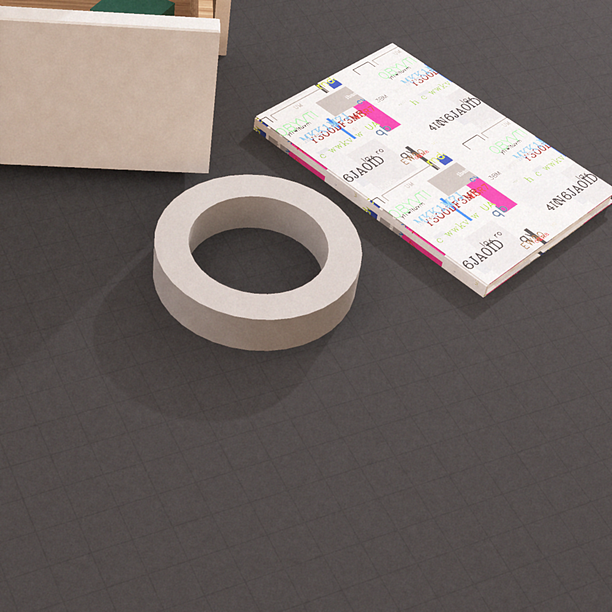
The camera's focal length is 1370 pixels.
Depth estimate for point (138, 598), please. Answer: The camera is 0.61 m from point (138, 598).
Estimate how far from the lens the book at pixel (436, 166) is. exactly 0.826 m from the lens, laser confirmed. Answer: 0.826 m, as you mentioned.
